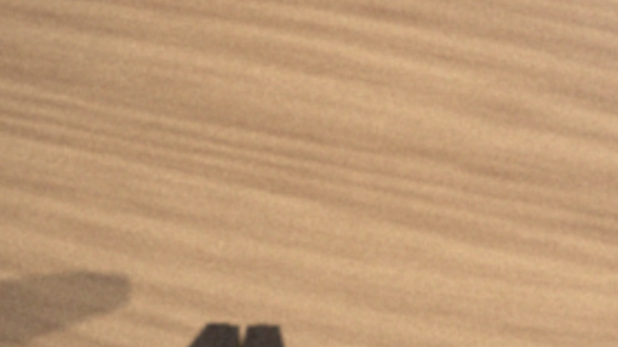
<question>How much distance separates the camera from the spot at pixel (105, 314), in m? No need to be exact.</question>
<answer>Close to 0.17 m.</answer>
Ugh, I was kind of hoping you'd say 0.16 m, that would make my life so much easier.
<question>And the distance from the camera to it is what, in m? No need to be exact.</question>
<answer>0.17 m from the camera.</answer>
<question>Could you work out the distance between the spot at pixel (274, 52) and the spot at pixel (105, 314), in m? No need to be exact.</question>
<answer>Roughly 0.09 m.</answer>
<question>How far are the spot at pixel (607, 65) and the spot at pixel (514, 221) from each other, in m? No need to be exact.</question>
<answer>About 0.04 m, straight-line.</answer>
